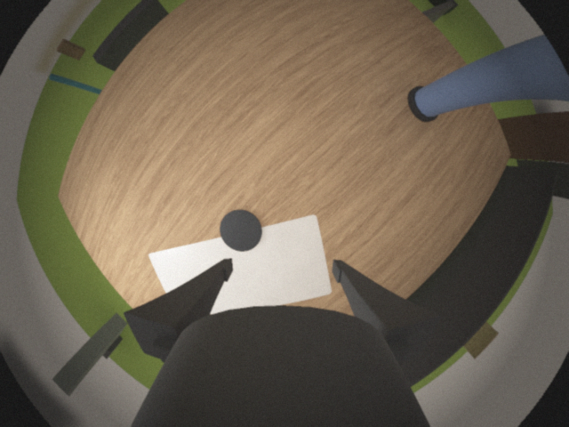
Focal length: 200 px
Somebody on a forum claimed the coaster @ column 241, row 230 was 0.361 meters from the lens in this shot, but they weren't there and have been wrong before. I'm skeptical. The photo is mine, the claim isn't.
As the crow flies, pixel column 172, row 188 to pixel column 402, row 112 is 0.545 meters.
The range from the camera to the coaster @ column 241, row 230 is 0.401 meters.
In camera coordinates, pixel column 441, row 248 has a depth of 0.413 meters.
